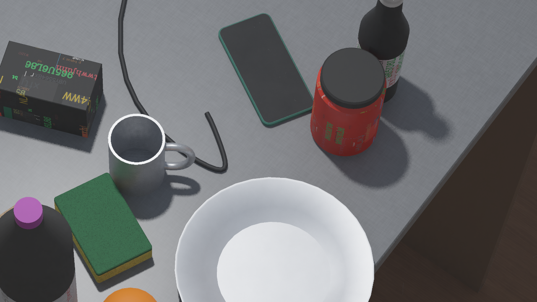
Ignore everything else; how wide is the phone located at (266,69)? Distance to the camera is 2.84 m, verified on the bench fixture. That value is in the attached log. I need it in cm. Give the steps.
Distance from the camera = 284.0 cm (your figure)
Opposite edges: (241, 82), (291, 56)
Apparent size = √((291 - 241)² + (82 - 56)²) = 56 px
Focal length ≈ 2080 px
Actual size = distance from the camera · apparent size / focal length = 284.0 · 56 / 2080 = 7.6 cm
